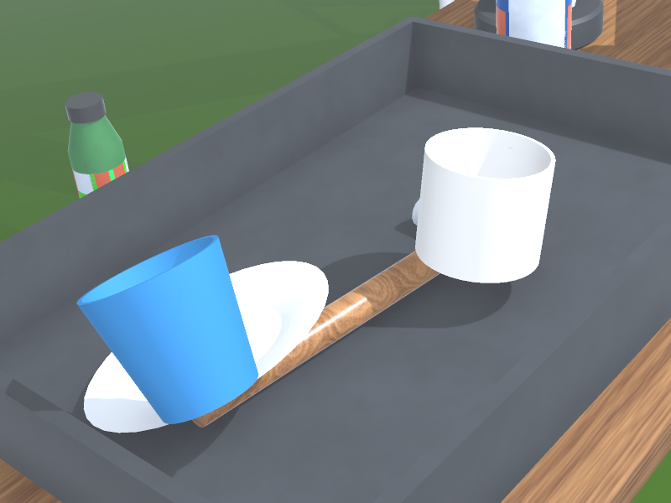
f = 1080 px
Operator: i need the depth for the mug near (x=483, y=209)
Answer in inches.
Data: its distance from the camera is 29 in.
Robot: 29 in
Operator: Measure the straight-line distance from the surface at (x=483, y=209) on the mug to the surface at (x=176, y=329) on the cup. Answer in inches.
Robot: 9.4 in
